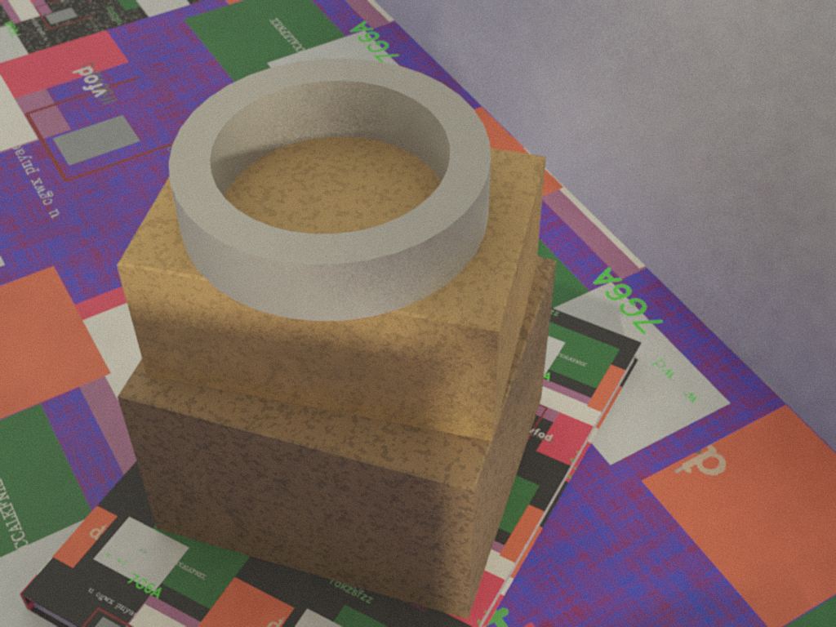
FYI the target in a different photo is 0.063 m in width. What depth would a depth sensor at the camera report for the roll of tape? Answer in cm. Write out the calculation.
Actual size ≈ 9.8 cm
Opposite edges: (171, 189), (489, 189)
Apparent size = 489 - 171 = 318 px
Focal length ≈ 1200 px
Distance = focal length · actual size / apparent size = 1200 · 9.8 / 318 = 37.0 cm
